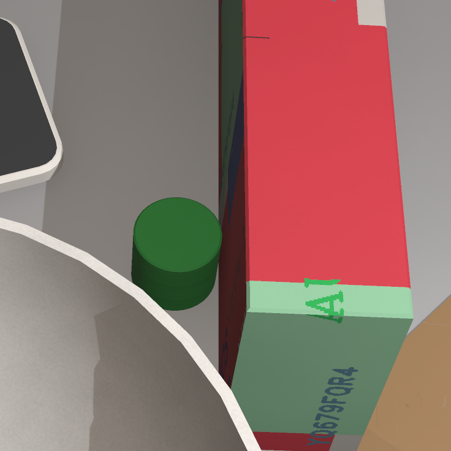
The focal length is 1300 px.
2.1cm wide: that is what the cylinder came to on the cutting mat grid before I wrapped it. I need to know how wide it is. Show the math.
Real size: about 2.1 cm (as stated)
There's nothing to calculate: the width is 2.1 cm.
